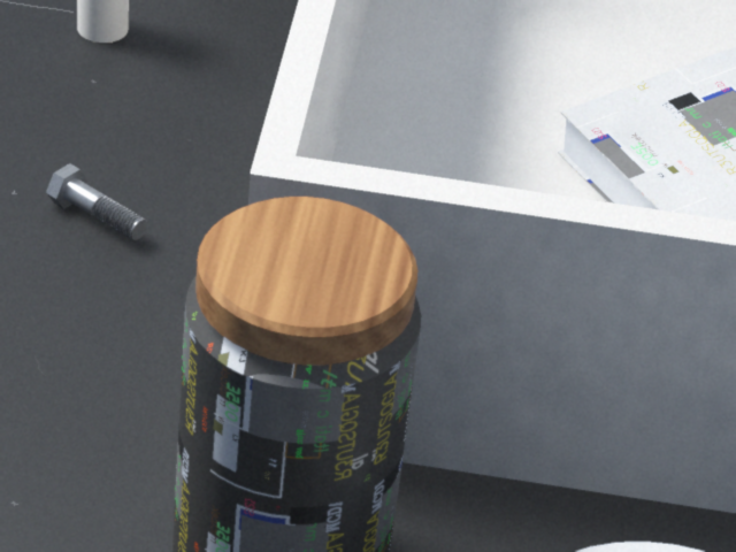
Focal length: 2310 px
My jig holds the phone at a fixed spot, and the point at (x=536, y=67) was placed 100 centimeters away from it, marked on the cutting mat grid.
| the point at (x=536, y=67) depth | 100 centimeters |
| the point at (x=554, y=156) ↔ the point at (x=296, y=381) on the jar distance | 31.4 centimeters |
